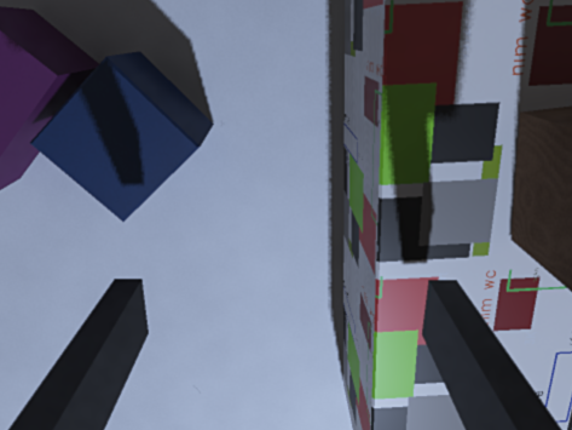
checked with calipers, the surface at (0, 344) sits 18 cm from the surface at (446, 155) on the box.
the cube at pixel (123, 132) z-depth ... 11 cm
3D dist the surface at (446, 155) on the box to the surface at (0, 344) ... 18 cm
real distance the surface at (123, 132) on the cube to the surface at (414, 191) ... 7 cm
